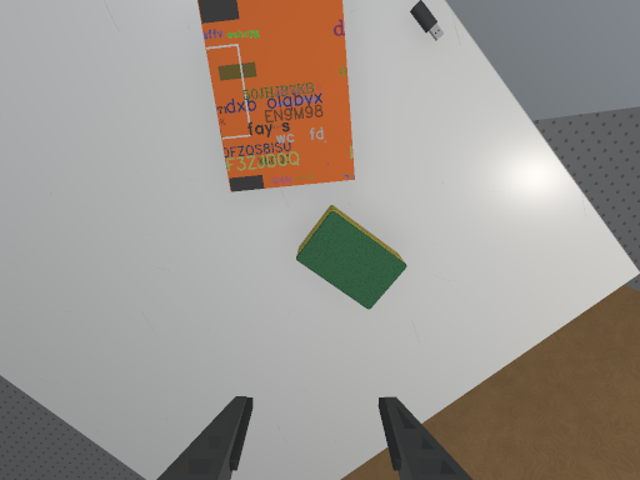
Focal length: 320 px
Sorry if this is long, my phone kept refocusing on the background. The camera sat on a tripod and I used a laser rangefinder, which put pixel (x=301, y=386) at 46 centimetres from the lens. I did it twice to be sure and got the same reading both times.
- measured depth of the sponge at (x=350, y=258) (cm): 36.2
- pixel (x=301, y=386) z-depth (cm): 46
